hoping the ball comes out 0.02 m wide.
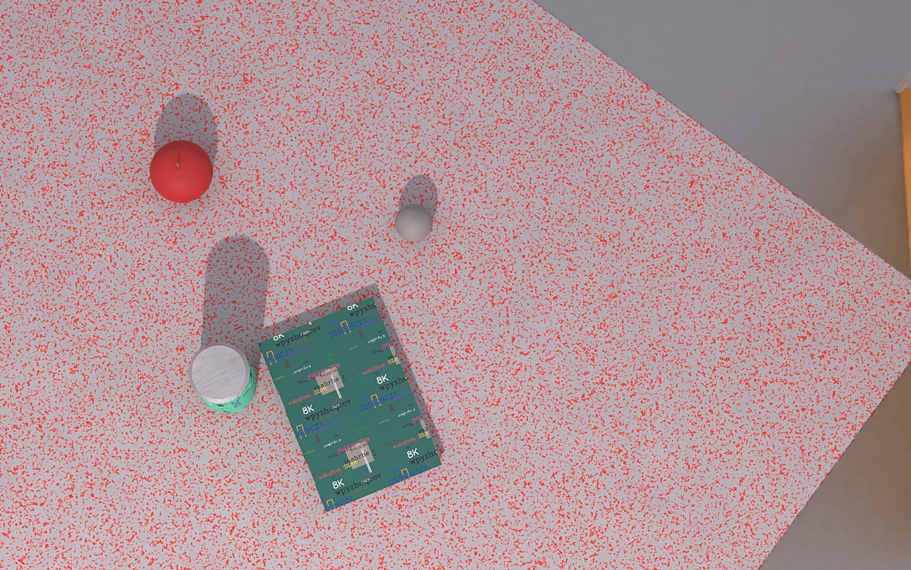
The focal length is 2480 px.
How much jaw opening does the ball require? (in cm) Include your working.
Distance from the camera ≈ 276.5 cm
Endpoints: (395, 222), (432, 222)
Span in the image = 432 - 395 = 37 px
Physical span = distance from the camera · span in the image / focal length = 276.5 · 37 / 2480 = 4.1 cm
